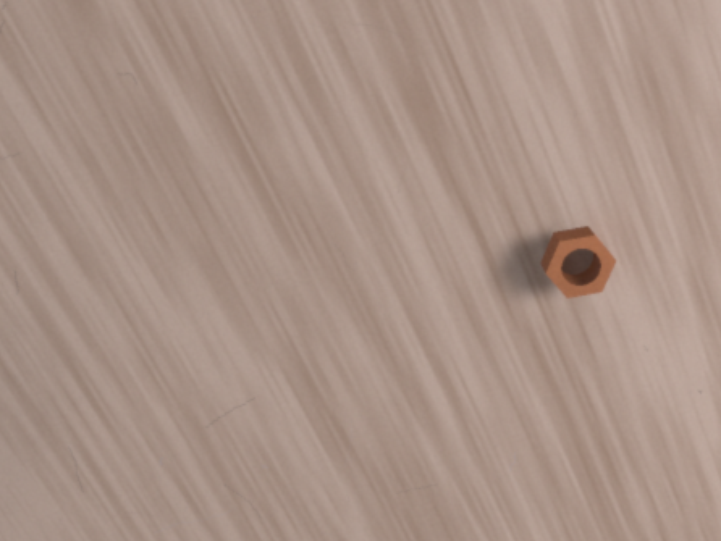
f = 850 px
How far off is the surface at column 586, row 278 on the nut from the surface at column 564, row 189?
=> 0.019 m.
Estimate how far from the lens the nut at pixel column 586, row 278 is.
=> 0.179 m.
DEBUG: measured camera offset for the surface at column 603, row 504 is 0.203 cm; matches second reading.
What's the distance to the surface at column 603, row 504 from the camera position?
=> About 0.203 m, going by the photo. Is 0.203 cm a typo?
